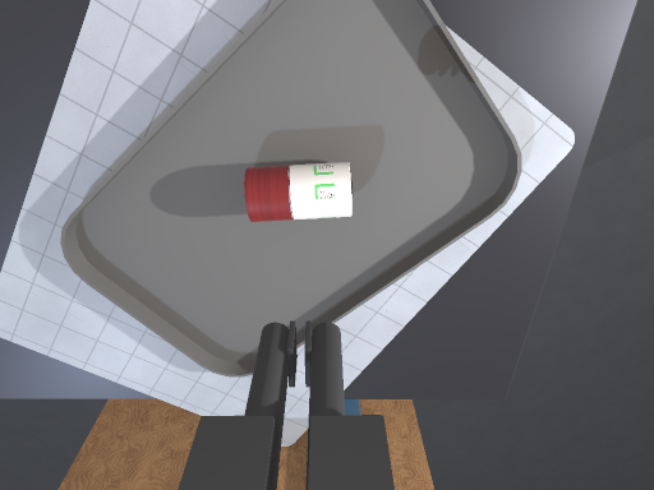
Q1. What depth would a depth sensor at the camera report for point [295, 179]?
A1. I'd say 232 millimeters.

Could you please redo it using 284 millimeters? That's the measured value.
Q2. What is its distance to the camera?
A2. I'll go with the given 284 millimeters.

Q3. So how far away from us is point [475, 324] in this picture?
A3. The depth is 398 millimeters.

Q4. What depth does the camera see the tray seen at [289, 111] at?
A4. Depth: 295 millimeters.

